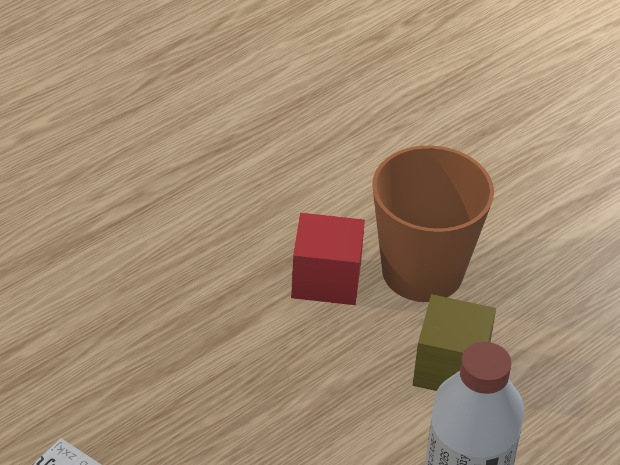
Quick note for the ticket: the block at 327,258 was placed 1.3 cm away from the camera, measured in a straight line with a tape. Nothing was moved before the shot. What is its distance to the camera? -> Roughly 1.293 metres. The 1.3 cm figure must have the wrong number or unit.
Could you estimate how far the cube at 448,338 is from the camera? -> Approximately 1.246 metres.
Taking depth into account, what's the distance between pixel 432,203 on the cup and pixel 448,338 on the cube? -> Approximately 0.136 metres.
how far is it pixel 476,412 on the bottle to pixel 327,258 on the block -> Approximately 0.222 metres.
